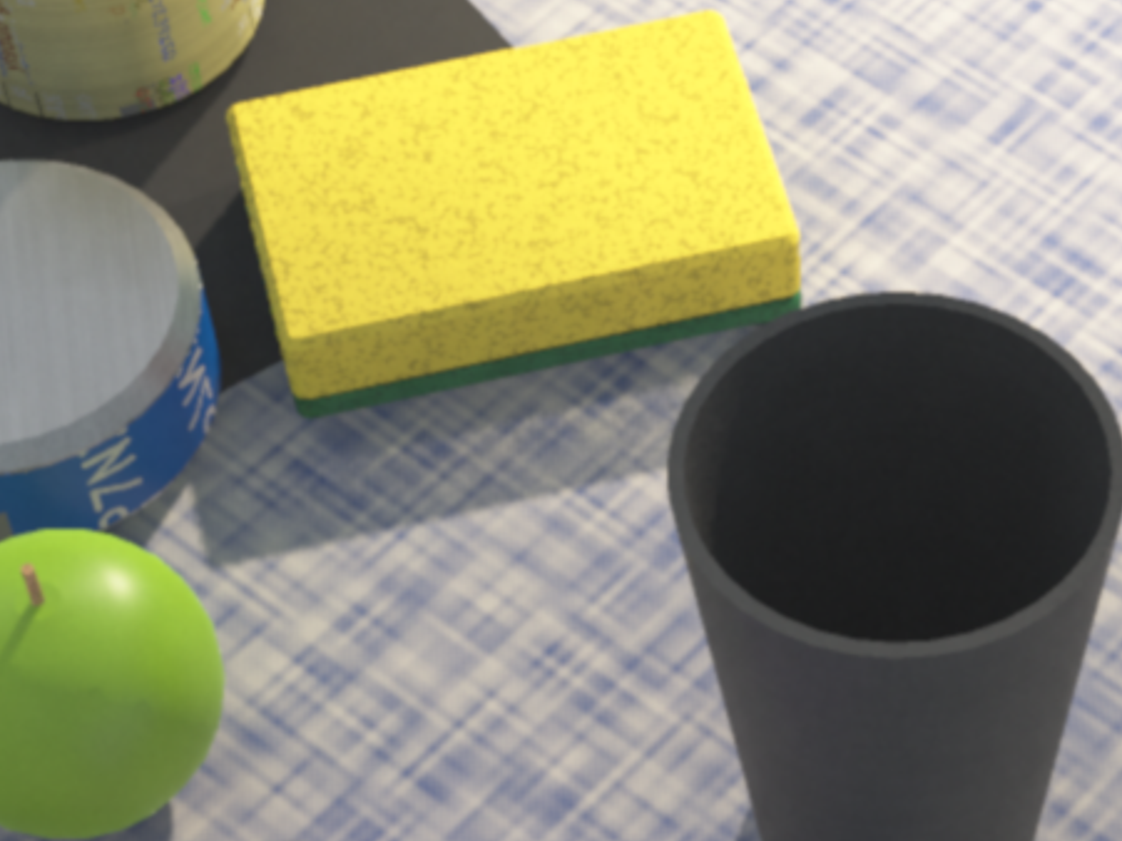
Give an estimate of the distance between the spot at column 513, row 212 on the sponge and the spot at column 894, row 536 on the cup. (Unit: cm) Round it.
13 cm
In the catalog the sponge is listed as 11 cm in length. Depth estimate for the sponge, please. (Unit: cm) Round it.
77 cm
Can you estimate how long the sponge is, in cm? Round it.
11 cm
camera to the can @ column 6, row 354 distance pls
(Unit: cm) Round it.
73 cm
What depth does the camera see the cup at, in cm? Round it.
69 cm
